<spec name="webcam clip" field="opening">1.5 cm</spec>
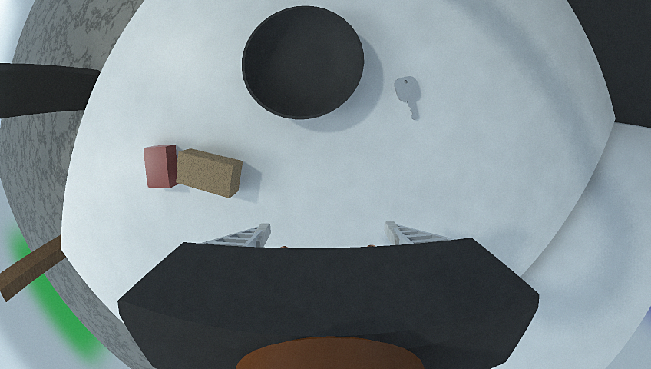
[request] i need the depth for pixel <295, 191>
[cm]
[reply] 26 cm
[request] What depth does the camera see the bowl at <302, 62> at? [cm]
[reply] 22 cm
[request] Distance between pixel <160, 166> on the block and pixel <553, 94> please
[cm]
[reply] 57 cm
